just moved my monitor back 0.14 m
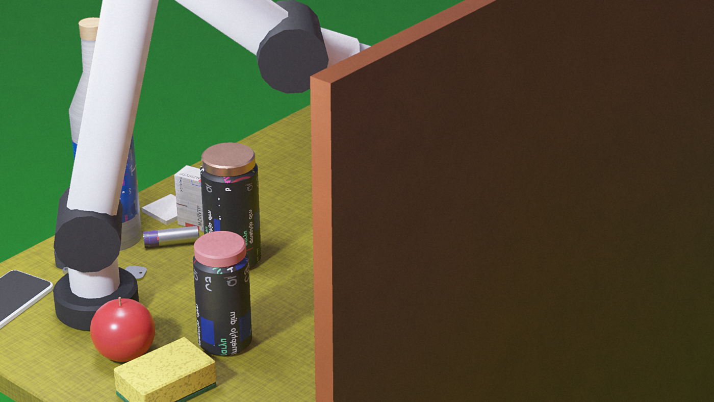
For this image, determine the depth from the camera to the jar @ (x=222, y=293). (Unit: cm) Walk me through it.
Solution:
Physical size: about 14.4 cm
Opposite edges: (219, 231), (225, 356)
Size in the image = sqrt((225 - 219)^2 + (356 - 231)^2) = 125 px
Focal length: about 1430 px
Depth = focal length * physical size / size in the image = 1430 * 14.4 / 125 = 164.7 cm
